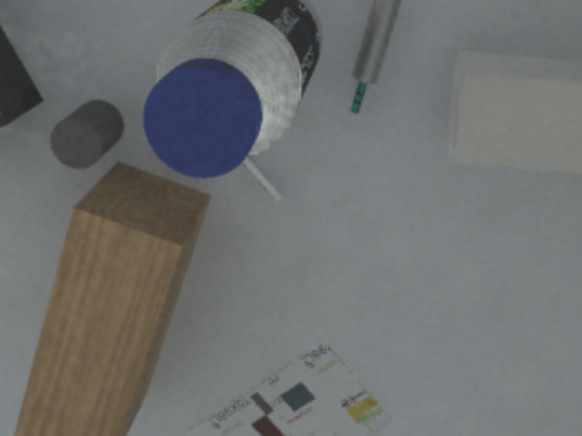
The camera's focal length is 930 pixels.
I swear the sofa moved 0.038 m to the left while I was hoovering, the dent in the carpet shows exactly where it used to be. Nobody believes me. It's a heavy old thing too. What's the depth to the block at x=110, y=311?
0.364 m.
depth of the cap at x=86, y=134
0.368 m.
